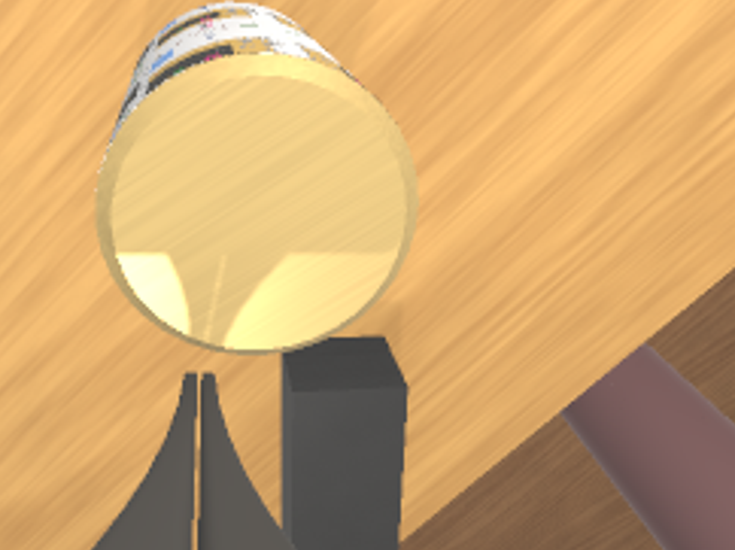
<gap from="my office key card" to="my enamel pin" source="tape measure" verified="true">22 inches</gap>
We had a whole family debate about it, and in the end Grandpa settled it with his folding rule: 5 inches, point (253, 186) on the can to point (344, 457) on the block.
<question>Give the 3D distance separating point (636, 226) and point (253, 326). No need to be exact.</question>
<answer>It comes to 6 inches.</answer>
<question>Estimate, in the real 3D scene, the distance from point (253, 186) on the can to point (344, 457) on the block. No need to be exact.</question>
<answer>Straight line: 5 inches.</answer>
